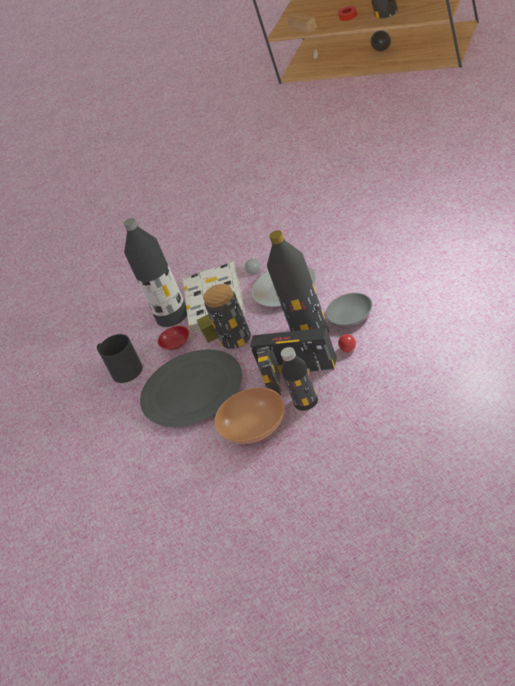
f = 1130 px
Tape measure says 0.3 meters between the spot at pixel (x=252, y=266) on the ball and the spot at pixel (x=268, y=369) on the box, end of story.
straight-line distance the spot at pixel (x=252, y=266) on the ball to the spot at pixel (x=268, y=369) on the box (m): 0.3
